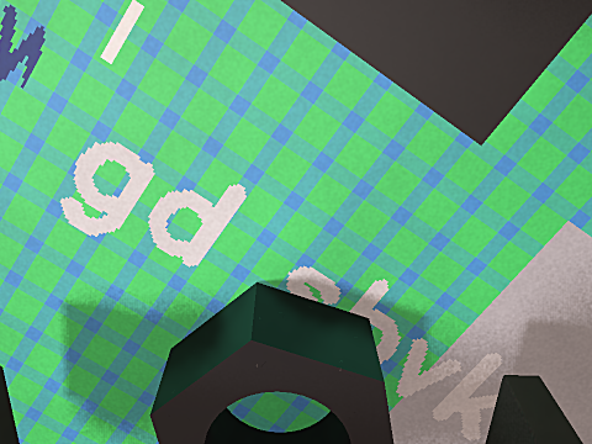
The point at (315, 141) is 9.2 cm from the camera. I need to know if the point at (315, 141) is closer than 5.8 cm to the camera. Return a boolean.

False

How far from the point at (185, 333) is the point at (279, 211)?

2.6 cm

